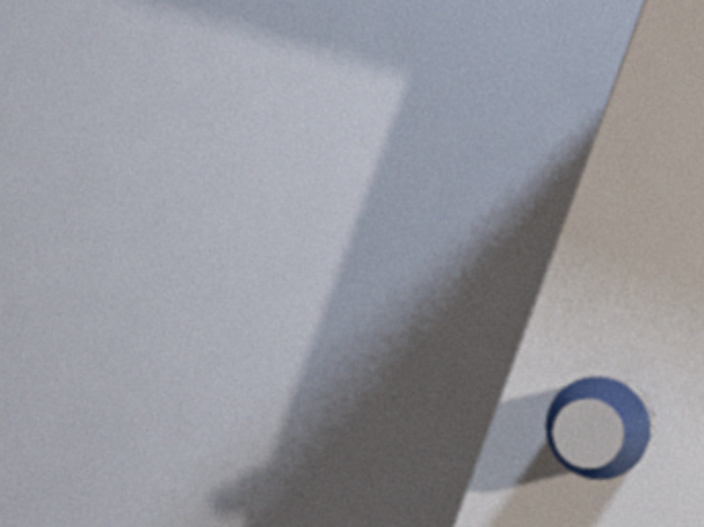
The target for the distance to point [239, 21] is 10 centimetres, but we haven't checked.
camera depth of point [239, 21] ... 142.8 centimetres.
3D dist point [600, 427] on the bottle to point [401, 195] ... 92.6 centimetres.
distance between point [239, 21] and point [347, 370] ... 58.4 centimetres.
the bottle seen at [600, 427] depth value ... 38.8 centimetres.
